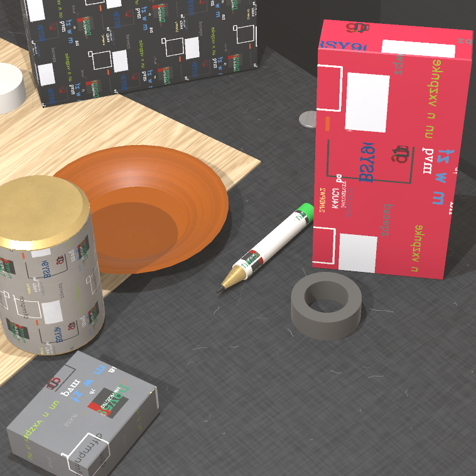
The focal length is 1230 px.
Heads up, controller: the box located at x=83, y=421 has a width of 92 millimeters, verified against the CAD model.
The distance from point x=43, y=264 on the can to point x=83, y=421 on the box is 139 millimeters.
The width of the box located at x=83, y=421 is 92 millimeters.
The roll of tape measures 66 millimeters across.
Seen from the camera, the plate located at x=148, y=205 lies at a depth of 1288 millimeters.
